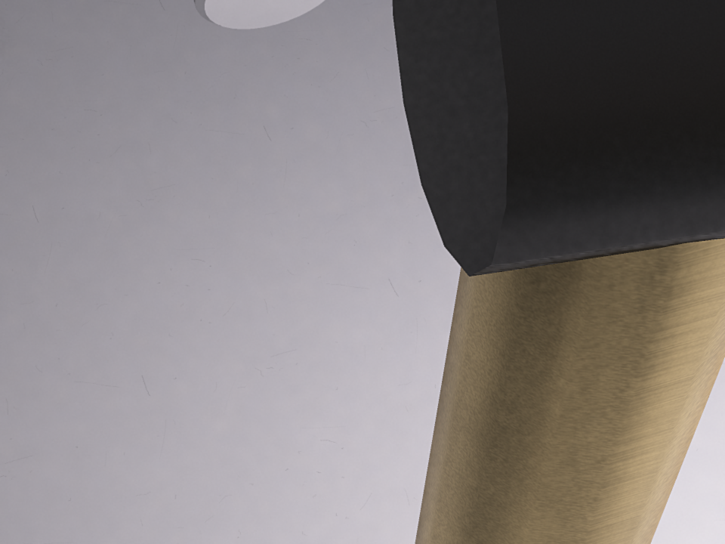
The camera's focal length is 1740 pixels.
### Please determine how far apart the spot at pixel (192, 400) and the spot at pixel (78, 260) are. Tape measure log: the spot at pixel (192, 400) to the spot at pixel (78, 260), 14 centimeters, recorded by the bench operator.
14 centimeters

